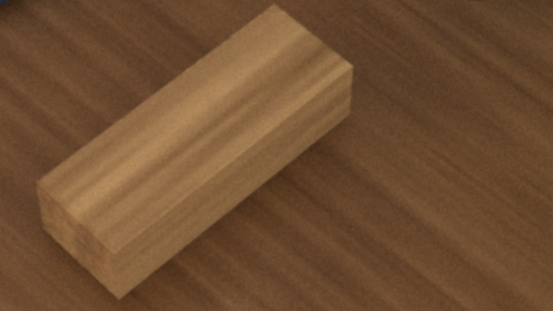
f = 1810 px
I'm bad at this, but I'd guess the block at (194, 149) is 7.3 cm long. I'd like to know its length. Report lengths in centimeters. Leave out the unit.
8
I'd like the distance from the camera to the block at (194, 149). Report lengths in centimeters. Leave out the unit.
42.2
